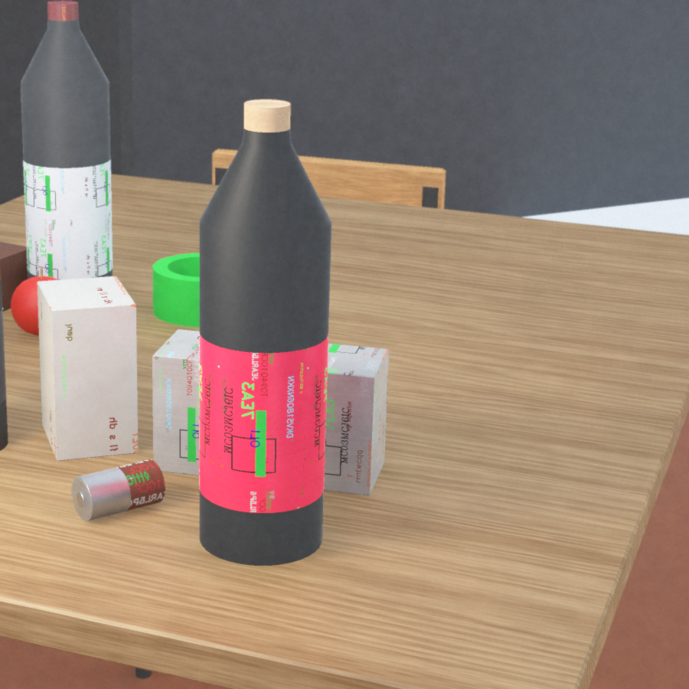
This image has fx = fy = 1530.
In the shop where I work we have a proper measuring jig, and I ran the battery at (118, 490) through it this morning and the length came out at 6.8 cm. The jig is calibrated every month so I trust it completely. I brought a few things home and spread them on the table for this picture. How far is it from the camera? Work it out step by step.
Actual span = 6.8 cm (your figure)
Opposite edges: (72, 501), (163, 478)
Span in the image = sqrt((163 - 72)**2 + (501 - 478)**2) = 94 px
Distance = focal length * actual span / span in the image = 1530 * 6.8 / 94 = 110.7 cm
